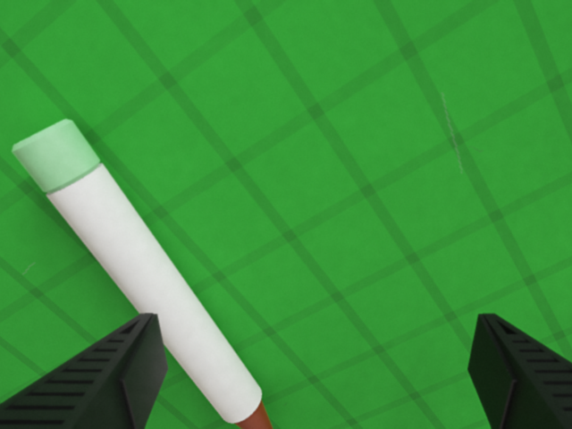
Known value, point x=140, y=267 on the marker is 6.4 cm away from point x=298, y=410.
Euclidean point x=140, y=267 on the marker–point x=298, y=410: 6.4 cm
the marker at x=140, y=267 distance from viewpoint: 9.1 cm
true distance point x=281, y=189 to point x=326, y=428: 7.6 cm
